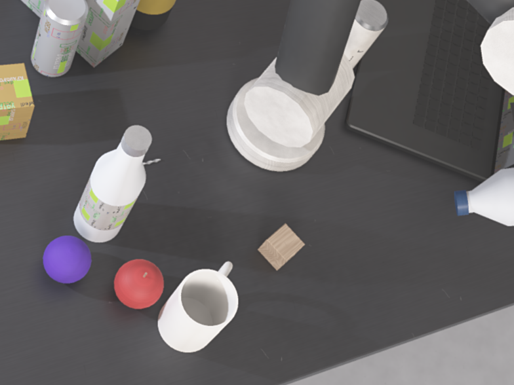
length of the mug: 0.11 metres
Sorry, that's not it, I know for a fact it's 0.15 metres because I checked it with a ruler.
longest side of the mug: 0.15 metres
